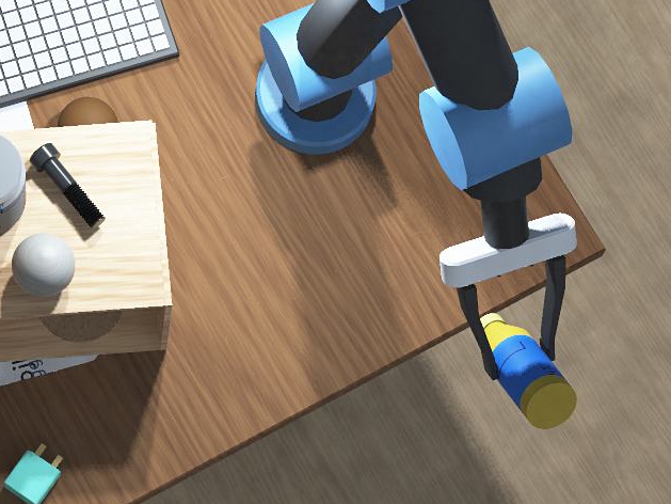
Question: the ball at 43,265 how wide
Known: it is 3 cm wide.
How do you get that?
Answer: Physical size = 3.0 cm (as stated)
No estimate is needed, so the answer is 3.0 cm.
